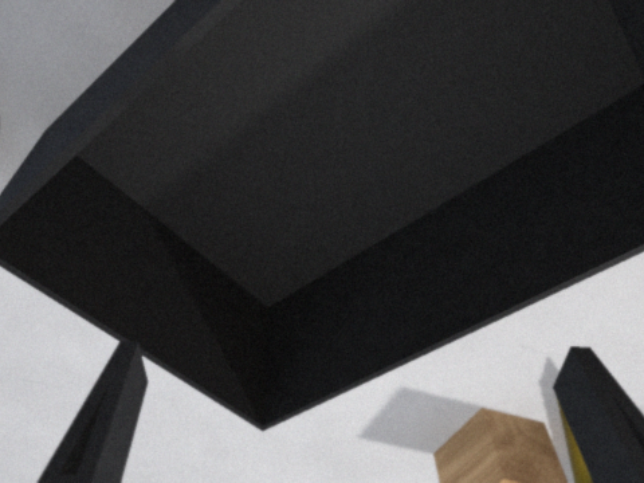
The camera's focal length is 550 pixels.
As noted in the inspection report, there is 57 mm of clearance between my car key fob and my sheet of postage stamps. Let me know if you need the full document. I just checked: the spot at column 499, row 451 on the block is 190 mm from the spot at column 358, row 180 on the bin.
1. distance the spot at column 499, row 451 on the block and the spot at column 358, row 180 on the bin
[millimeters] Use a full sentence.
The segment joining the spot at column 499, row 451 on the block and the spot at column 358, row 180 on the bin has a length of 190 mm.
